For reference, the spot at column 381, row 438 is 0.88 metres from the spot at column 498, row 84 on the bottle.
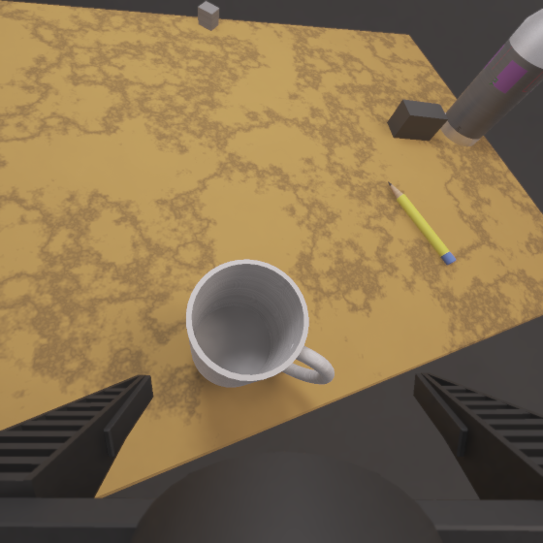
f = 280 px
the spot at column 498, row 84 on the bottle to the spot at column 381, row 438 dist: 0.88 metres
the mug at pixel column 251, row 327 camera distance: 0.258 metres
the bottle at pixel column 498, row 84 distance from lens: 0.379 metres
